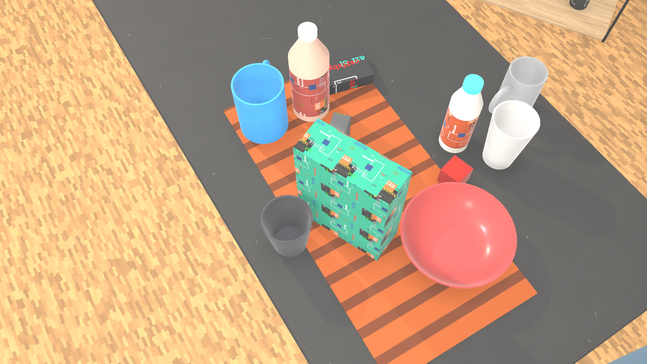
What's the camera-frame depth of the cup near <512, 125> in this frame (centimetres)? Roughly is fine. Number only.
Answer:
96
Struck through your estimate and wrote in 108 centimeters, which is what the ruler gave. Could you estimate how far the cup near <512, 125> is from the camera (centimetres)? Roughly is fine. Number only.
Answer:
108
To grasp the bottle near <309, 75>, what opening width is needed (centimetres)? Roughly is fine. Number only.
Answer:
7
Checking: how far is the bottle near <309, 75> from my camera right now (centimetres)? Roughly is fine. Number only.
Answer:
104
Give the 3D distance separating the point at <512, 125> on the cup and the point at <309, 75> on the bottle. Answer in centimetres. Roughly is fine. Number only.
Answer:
39
